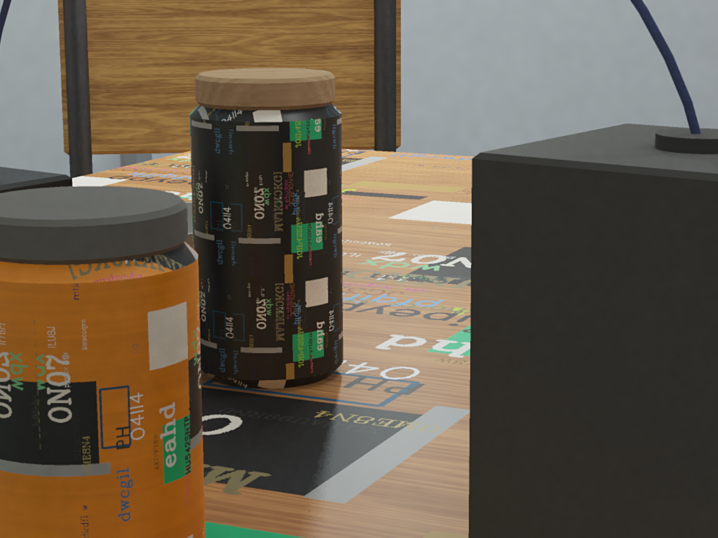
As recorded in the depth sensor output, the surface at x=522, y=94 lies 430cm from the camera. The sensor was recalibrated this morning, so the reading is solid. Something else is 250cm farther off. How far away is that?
Going by the figure you gave, it's 680cm.
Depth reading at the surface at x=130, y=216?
The depth is 64.1cm.
